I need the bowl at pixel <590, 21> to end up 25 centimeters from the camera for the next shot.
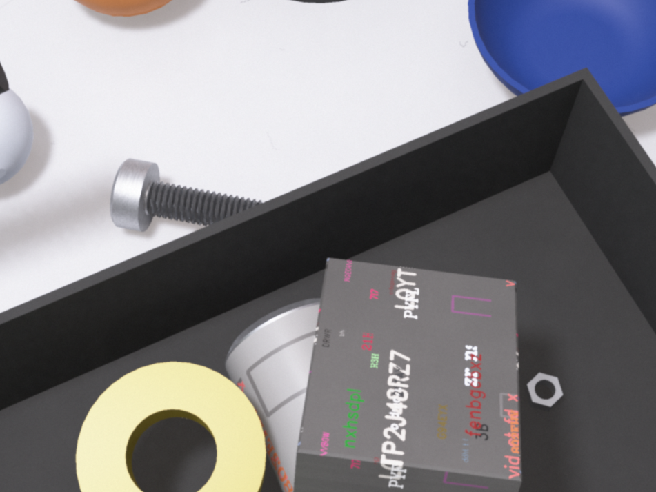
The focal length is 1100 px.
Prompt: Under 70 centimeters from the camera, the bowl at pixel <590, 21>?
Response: Yep

